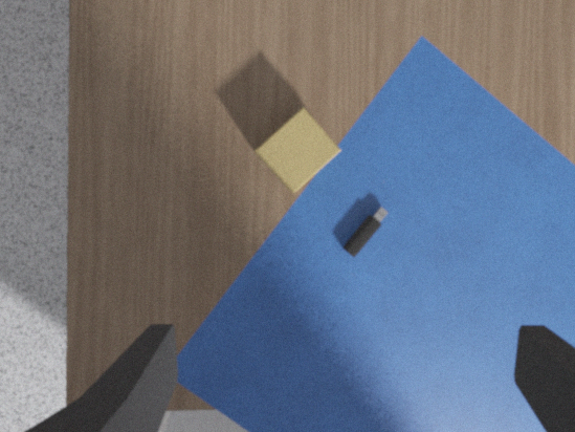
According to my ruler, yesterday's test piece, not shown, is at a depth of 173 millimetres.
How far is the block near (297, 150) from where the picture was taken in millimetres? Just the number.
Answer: 385
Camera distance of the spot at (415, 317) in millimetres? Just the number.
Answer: 446
